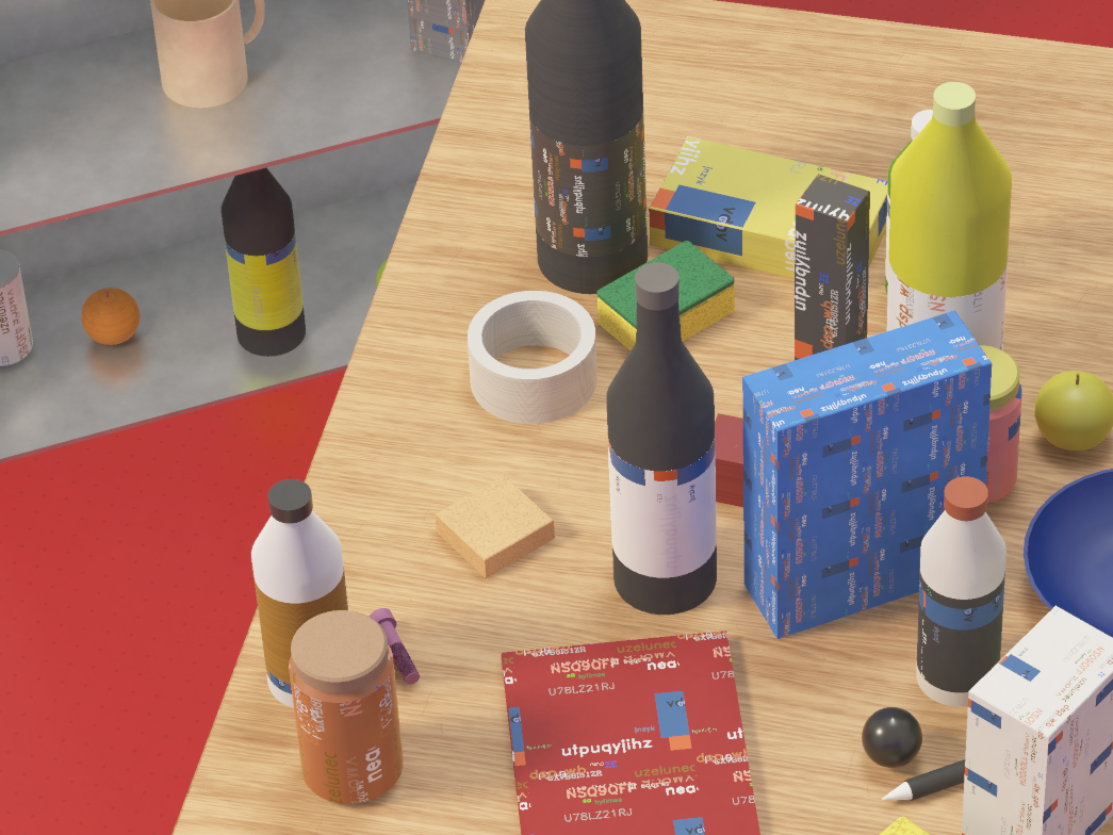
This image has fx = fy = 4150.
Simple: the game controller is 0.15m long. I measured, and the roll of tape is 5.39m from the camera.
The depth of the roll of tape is 5.39m.
